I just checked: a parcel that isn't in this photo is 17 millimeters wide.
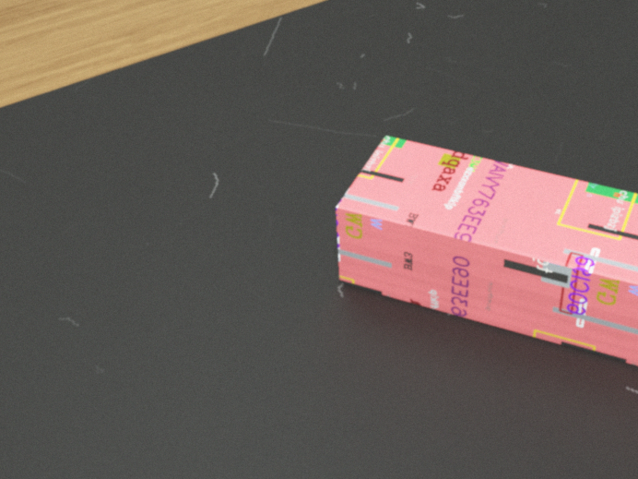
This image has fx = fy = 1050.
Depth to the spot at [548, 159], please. 428 millimeters
